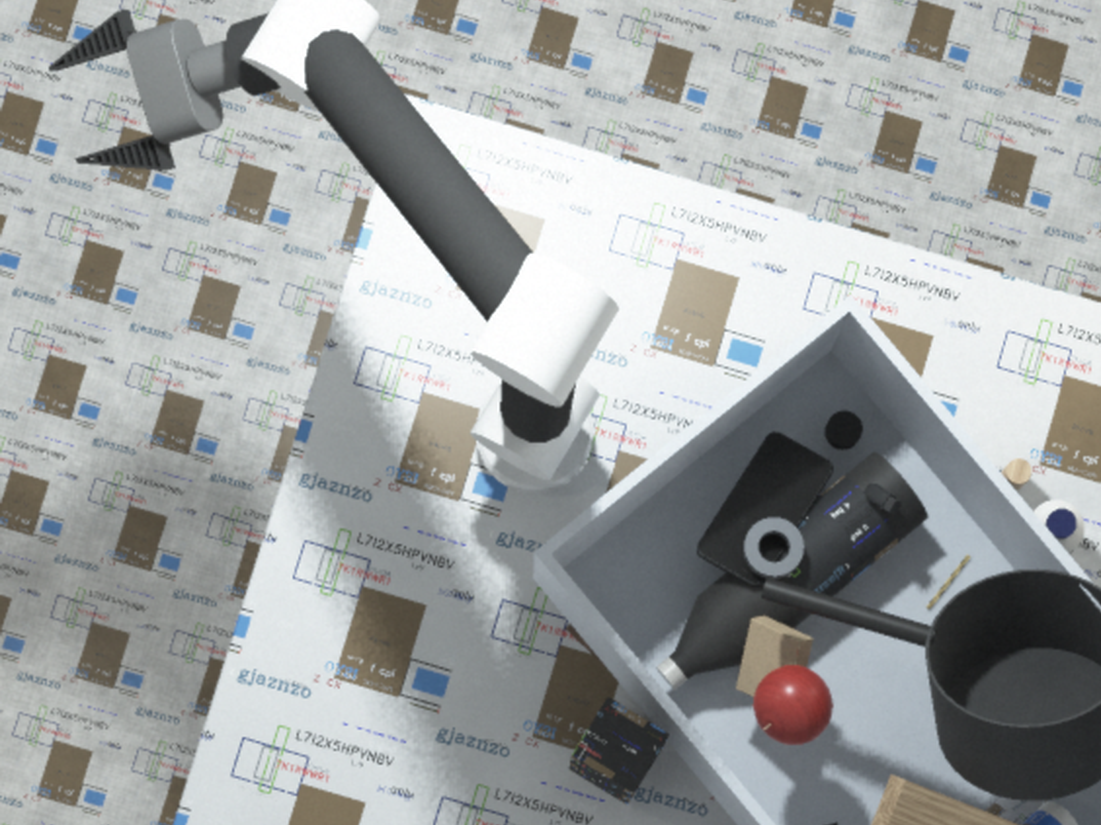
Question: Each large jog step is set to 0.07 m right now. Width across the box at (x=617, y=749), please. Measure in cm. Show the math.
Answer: Distance ~ 352.0 cm
Edge pixels: (586, 731), (649, 770)
Size in pixels = sqrt((649 - 586)**2 + (770 - 731)**2) = 74 px
Focal length ~ 3660 px
Actual size = distance * size in pixels / focal length = 352.0 * 74 / 3660 = 7.1 cm
